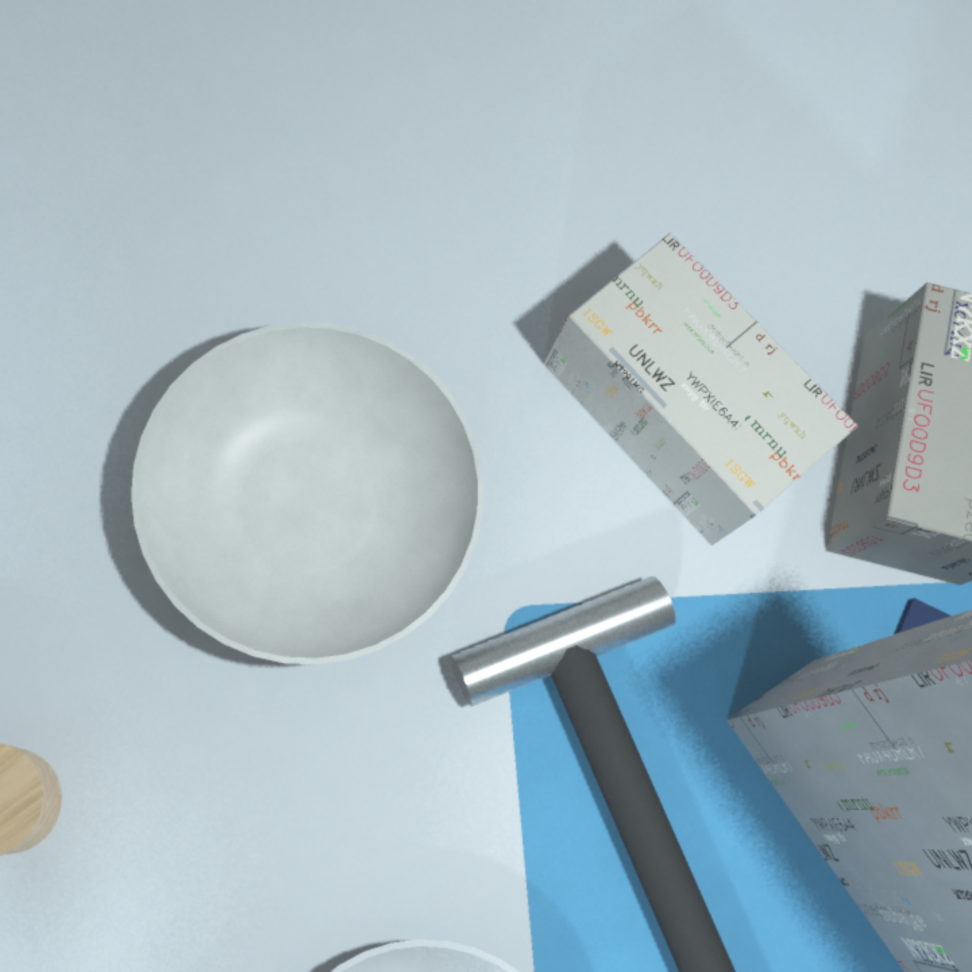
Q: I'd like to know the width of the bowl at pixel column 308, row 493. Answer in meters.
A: 0.173 m
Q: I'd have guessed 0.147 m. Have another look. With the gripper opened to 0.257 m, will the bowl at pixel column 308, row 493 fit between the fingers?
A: Yes
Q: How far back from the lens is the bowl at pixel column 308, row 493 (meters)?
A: 0.706 m
